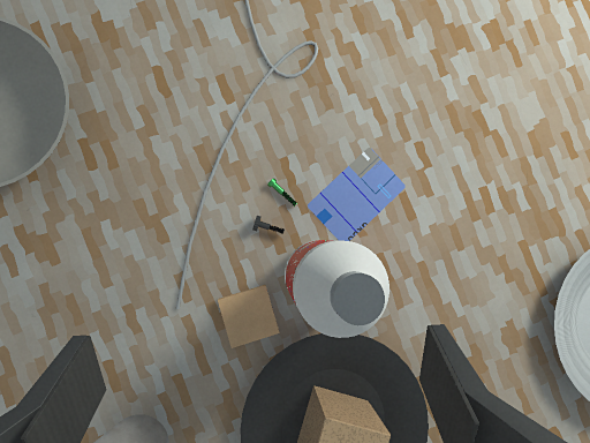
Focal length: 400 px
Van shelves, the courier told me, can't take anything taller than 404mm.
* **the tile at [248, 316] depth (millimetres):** 373
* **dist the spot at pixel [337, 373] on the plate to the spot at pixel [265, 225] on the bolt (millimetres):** 155
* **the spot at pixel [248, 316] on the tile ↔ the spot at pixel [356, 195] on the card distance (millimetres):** 155
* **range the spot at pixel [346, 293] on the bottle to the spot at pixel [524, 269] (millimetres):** 268
